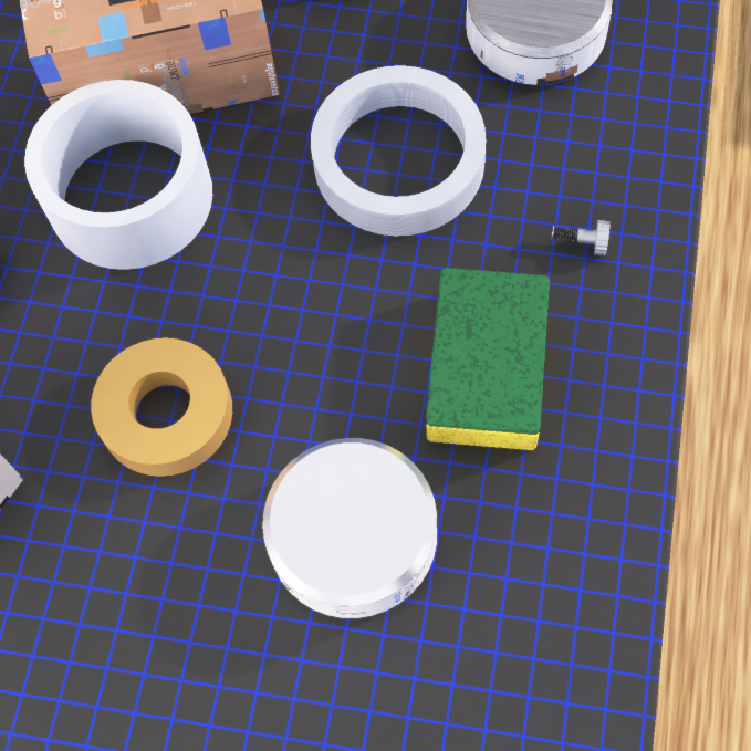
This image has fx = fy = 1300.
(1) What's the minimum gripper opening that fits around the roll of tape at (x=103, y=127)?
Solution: approx. 9 cm
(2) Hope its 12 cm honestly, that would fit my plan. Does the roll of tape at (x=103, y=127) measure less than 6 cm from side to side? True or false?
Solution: false
